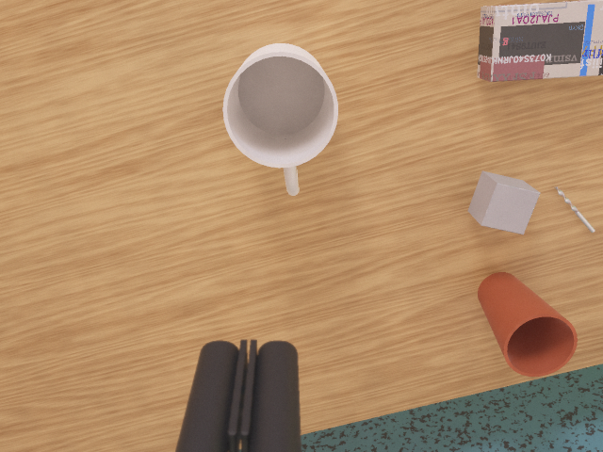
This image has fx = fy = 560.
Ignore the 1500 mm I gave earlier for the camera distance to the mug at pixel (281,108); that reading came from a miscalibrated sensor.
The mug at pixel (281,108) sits 518 mm from the camera.
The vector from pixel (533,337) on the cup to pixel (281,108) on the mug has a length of 330 mm.
